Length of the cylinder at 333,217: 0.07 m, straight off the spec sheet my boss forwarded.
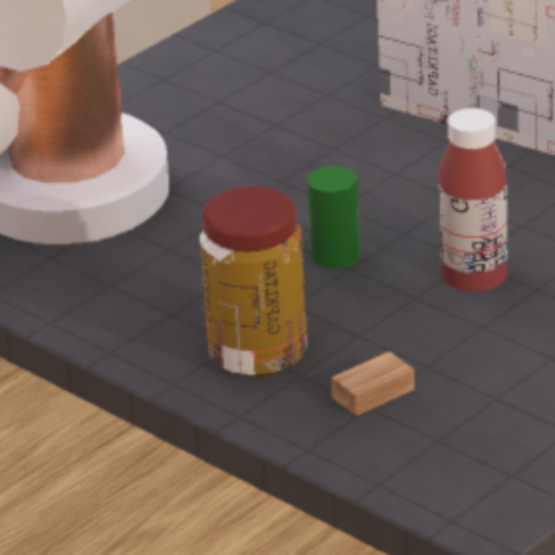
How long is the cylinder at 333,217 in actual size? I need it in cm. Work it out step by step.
Actual span = 7.0 cm (given)
No estimate is needed, so the answer is 7.0 cm.
